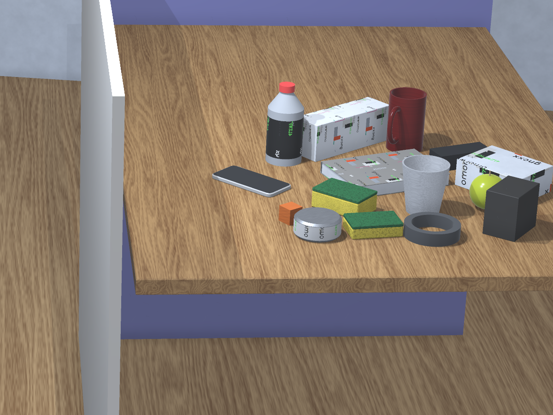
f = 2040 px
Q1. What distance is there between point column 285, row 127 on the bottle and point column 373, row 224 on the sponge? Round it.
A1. about 0.4 metres

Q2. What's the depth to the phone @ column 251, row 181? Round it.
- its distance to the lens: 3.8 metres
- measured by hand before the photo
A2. 3.8 metres

